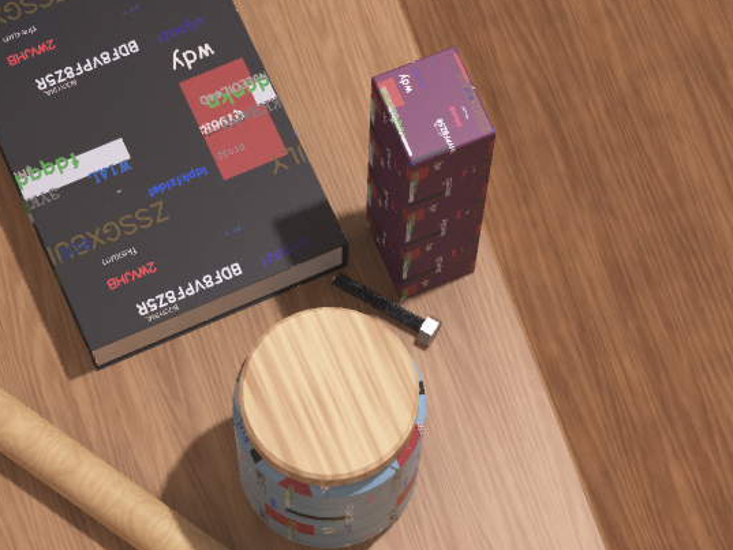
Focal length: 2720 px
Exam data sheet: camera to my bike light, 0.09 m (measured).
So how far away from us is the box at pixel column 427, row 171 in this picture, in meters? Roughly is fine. 1.17 m.
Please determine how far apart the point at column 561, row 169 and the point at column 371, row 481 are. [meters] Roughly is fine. 1.14 m.
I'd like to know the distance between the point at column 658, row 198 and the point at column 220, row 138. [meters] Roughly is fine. 1.03 m.
